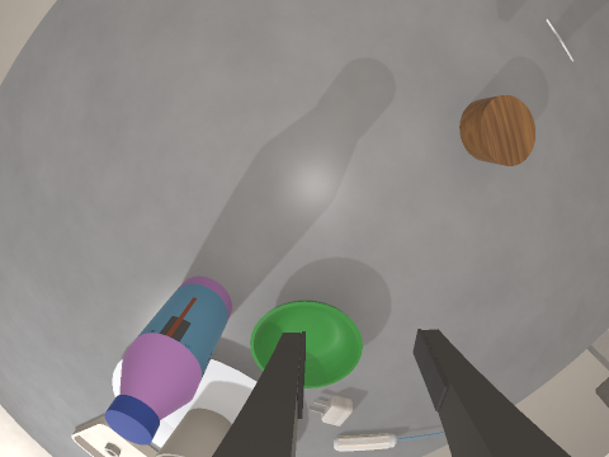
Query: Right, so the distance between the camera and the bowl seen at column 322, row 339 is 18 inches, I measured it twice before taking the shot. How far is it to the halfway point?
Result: That comes to 9 inches.
